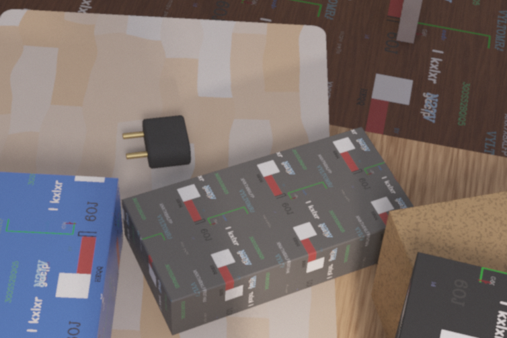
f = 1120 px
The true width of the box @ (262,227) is 0.09 meters.
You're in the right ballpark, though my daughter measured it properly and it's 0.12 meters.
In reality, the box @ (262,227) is 0.12 meters wide.
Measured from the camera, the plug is 0.99 meters away.
